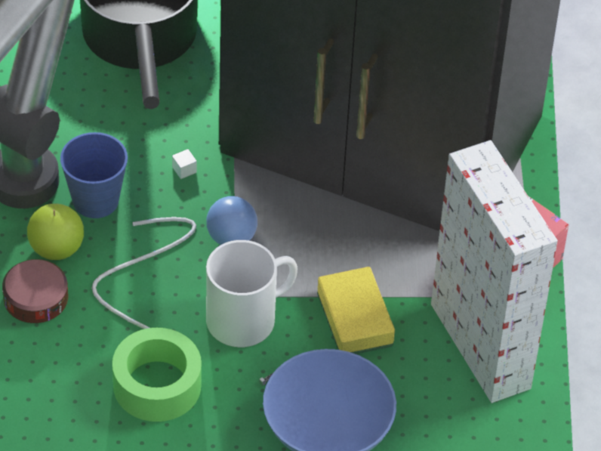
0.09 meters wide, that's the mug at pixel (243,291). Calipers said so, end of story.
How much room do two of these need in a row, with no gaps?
It works out to 0.18 meters.
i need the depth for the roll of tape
It's 2.98 meters away.
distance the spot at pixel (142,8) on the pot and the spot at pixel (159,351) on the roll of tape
I get 0.57 meters.
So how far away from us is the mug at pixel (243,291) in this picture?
3.05 meters from the camera.
